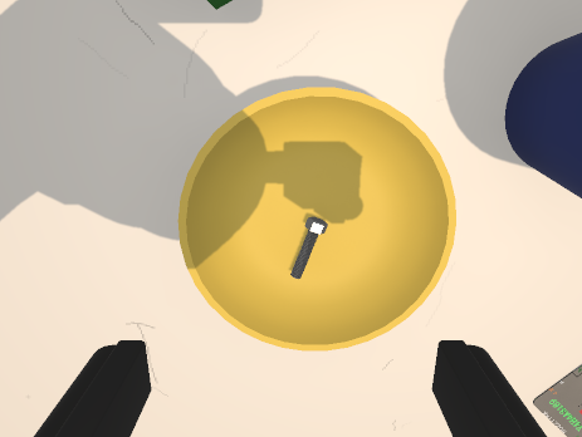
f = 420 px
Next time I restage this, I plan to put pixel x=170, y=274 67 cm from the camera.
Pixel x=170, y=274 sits 19 cm from the camera.
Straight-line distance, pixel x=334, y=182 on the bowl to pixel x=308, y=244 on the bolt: 2.8 cm.
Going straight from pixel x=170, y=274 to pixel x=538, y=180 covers 16.6 cm.
